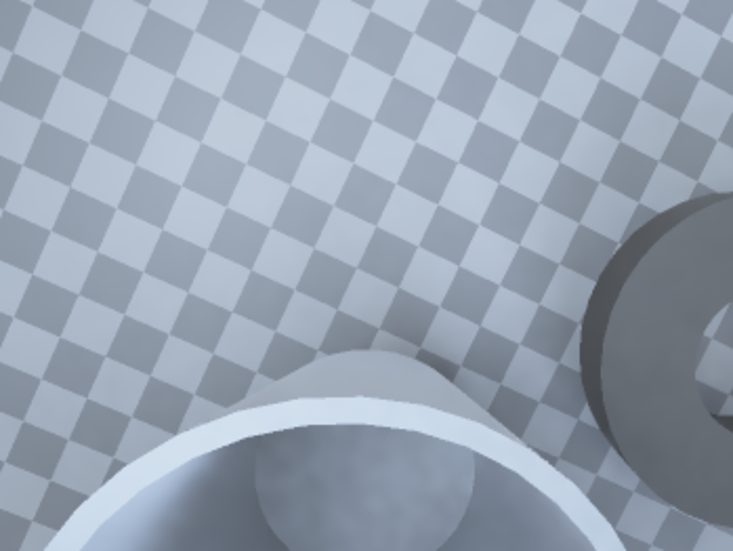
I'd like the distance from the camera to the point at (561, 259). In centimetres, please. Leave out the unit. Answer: 17.4
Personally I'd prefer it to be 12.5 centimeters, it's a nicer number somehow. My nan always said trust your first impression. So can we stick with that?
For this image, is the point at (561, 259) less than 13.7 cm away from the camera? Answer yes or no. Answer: No.
